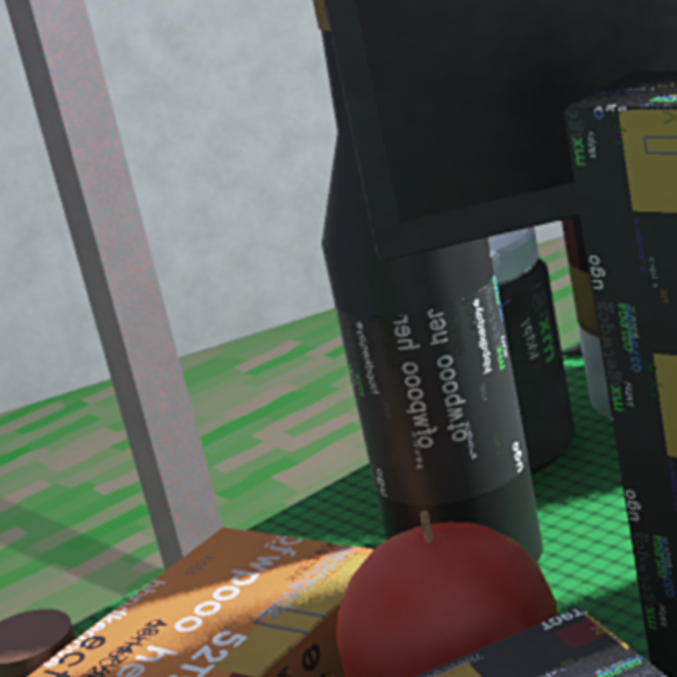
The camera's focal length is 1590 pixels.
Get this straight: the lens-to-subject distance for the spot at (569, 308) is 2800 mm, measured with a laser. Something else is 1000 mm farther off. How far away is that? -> 3800 mm
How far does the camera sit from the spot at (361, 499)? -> about 604 mm
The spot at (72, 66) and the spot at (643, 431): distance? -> about 1474 mm
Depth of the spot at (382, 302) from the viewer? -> about 486 mm
